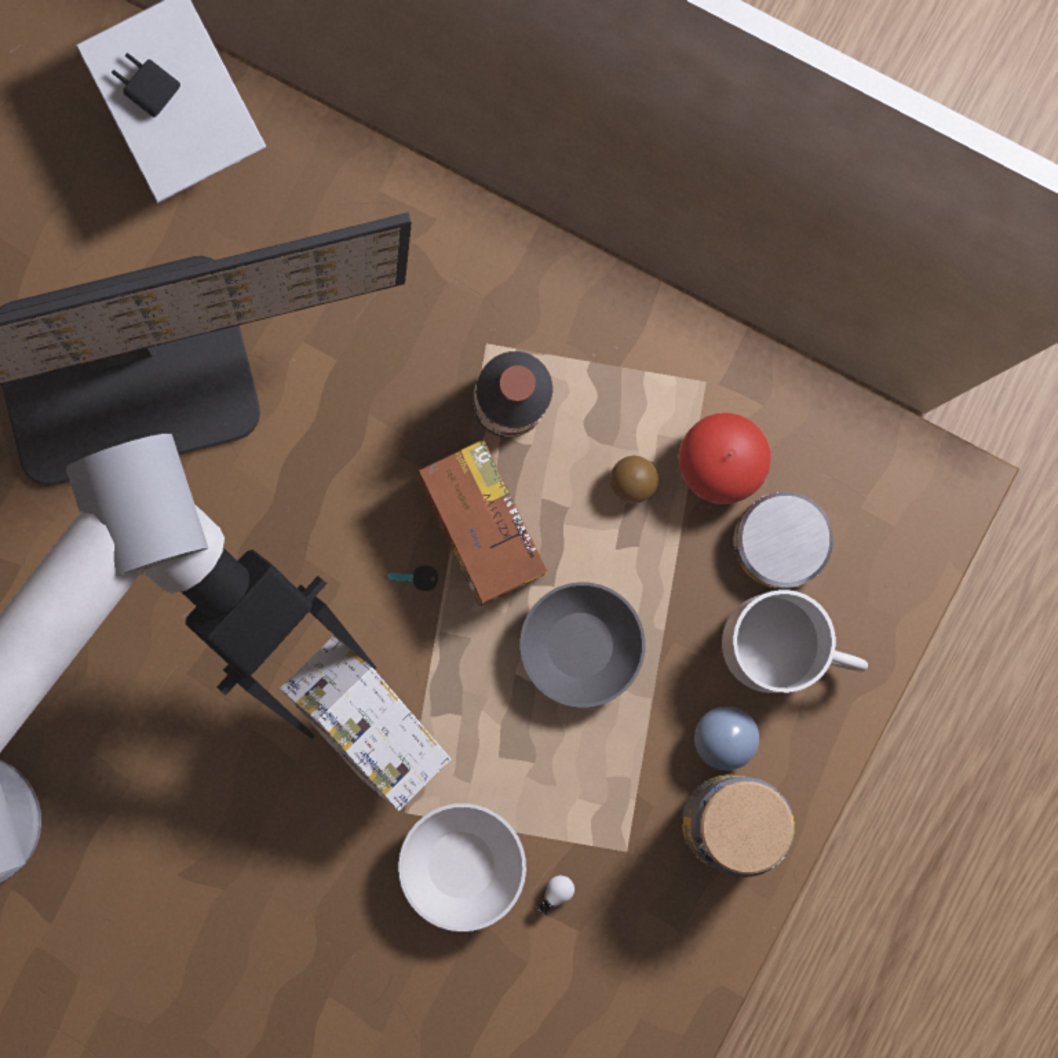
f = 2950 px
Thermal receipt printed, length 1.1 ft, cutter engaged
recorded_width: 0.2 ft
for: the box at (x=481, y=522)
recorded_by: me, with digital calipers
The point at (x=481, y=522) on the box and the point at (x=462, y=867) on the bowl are 0.9 ft apart.
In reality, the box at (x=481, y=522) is 0.2 ft wide.
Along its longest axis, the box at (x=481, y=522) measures 0.4 ft.
